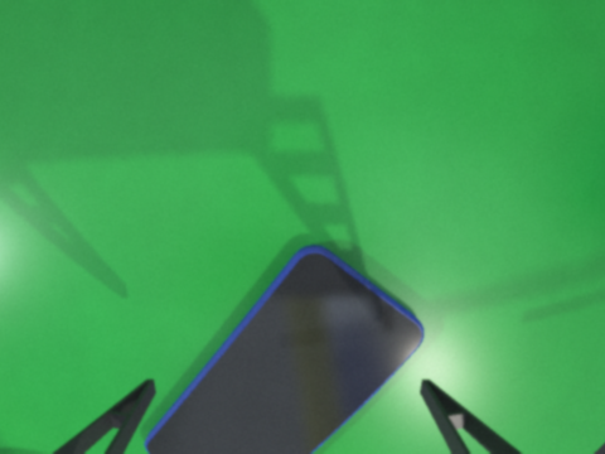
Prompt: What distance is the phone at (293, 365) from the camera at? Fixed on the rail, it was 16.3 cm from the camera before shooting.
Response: 16.3 cm

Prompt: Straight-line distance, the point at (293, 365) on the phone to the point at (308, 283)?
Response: 3.9 cm

